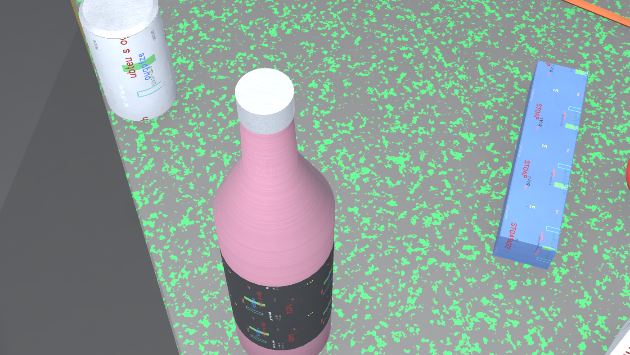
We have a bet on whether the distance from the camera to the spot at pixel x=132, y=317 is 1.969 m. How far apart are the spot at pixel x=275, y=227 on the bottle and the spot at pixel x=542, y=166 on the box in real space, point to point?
0.316 m

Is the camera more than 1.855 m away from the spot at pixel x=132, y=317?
no

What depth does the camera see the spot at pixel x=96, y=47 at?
0.714 m

